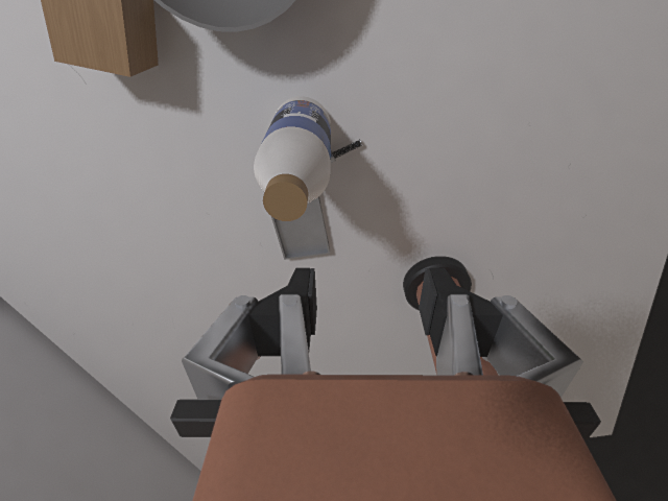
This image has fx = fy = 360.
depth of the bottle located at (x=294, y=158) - 25.5 cm.
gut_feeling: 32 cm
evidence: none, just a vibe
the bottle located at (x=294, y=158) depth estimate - 25.5 cm.
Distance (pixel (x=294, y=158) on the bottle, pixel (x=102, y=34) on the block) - 18.3 cm.
